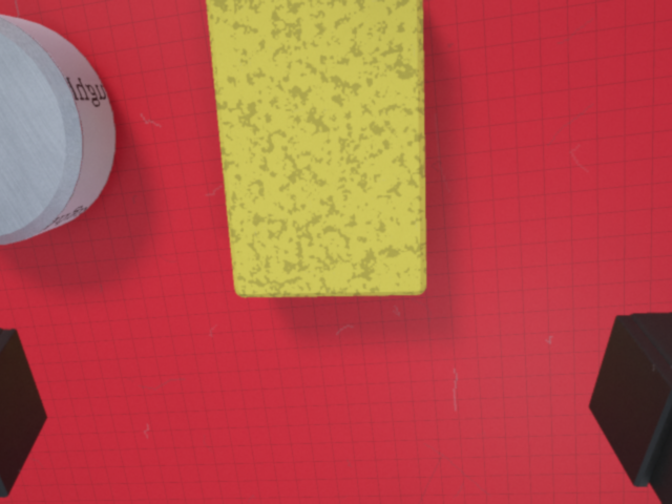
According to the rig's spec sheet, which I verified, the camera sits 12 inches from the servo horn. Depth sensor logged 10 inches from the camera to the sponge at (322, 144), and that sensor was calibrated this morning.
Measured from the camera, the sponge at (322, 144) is 10 inches away.
